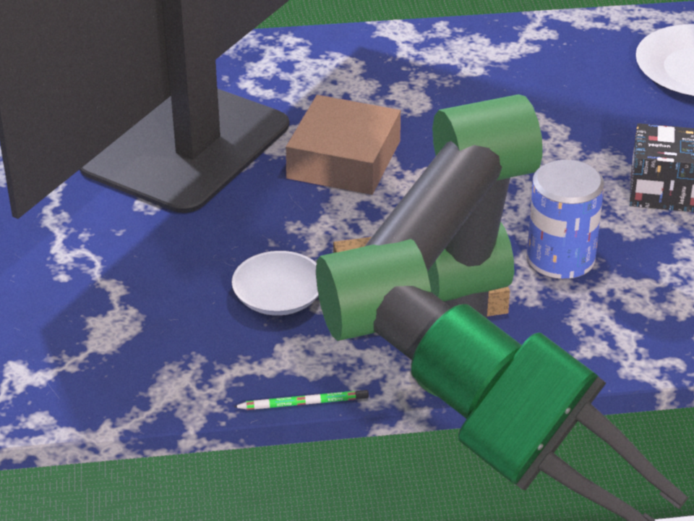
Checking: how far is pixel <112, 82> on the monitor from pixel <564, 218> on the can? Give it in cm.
50

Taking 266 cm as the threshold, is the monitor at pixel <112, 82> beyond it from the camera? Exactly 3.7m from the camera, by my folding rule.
Yes

